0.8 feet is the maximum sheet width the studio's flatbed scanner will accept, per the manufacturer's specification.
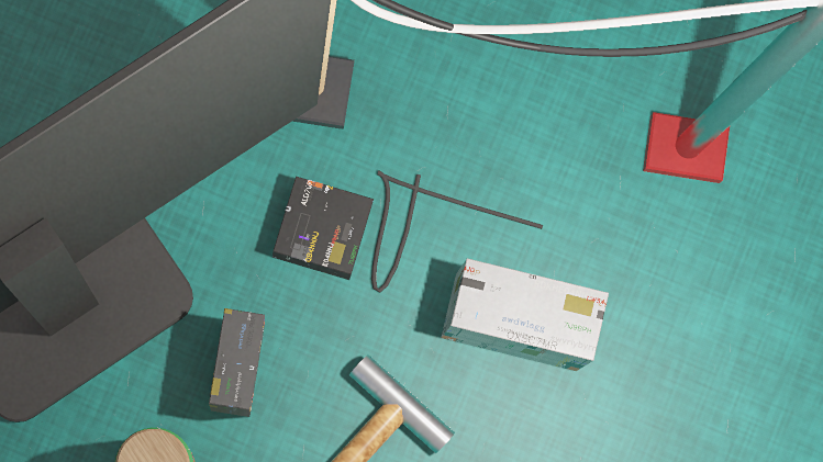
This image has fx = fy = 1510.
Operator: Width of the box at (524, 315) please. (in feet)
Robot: 0.3 feet
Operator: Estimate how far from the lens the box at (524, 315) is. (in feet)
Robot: 4.5 feet
